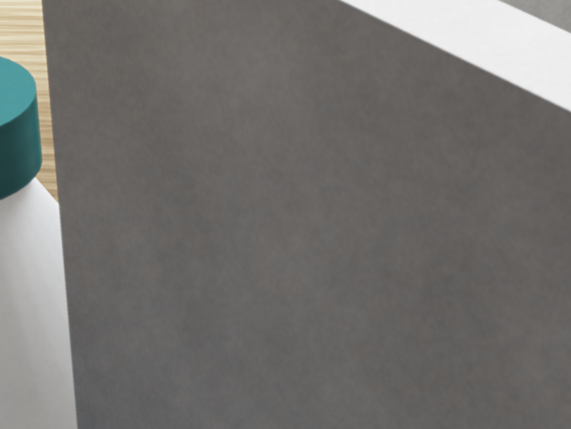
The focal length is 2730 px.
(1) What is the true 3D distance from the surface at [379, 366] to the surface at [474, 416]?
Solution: around 0.018 m
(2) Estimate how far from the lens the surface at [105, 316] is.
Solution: around 0.409 m
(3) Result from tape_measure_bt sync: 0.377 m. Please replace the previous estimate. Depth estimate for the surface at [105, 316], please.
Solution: 0.377 m
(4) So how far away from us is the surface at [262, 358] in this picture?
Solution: around 0.35 m
